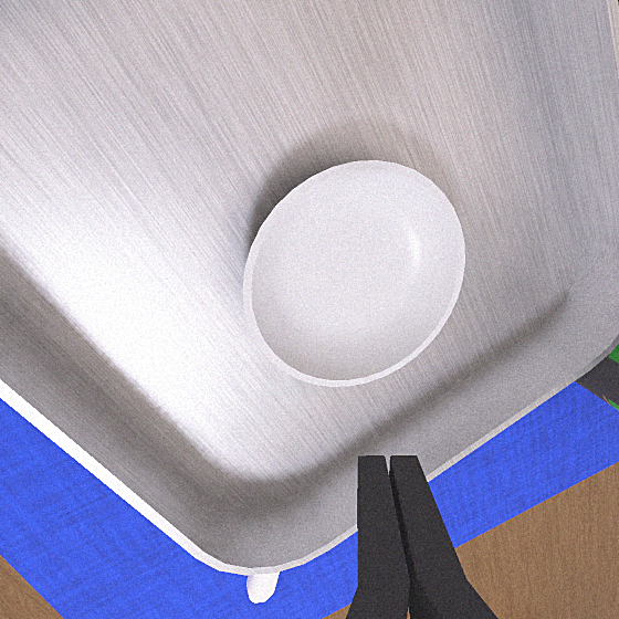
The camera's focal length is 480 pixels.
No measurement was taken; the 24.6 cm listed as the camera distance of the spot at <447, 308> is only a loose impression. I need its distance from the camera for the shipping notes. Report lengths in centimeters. 19.6 cm
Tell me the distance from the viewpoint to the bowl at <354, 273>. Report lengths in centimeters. 19.2 cm
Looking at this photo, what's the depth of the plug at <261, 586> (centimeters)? 23.9 cm
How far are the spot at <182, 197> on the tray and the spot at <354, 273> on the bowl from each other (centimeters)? 7.1 cm
